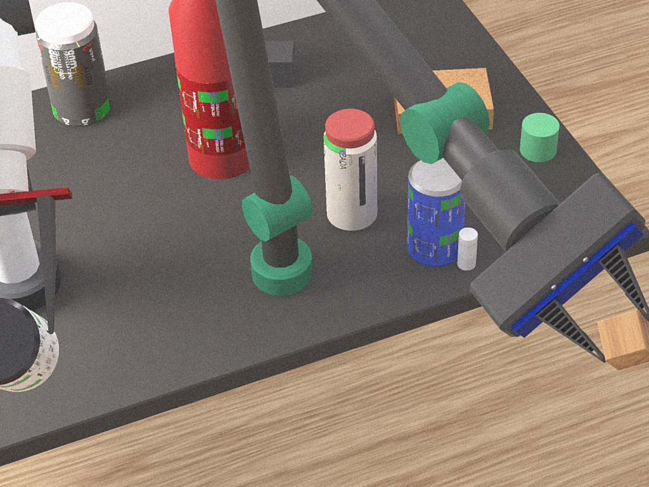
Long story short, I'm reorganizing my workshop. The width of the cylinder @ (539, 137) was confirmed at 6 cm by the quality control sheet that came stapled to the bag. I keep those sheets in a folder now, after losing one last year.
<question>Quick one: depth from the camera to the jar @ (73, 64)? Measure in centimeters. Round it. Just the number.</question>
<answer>232</answer>
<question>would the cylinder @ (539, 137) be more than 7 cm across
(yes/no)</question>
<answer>No</answer>
